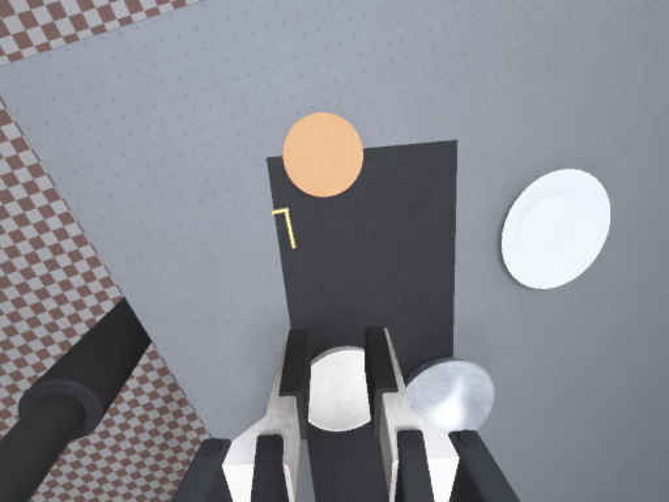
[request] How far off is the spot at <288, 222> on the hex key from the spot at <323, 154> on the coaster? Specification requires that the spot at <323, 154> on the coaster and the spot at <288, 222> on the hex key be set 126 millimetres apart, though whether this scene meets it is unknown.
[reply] A straight line from the spot at <323, 154> on the coaster to the spot at <288, 222> on the hex key would be 90 millimetres long.
